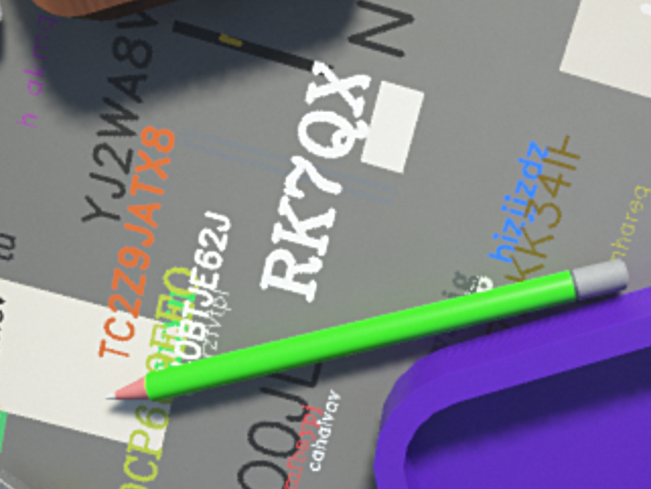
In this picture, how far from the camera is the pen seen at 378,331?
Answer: 0.2 m
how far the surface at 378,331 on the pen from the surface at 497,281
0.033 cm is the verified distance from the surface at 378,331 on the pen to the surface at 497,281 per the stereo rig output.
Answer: Roughly 0.033 m. The 0.033 cm figure must have the wrong number or unit.
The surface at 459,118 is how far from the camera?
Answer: 0.193 m
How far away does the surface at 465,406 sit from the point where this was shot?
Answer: 0.207 m
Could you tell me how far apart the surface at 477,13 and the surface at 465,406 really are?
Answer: 0.099 m
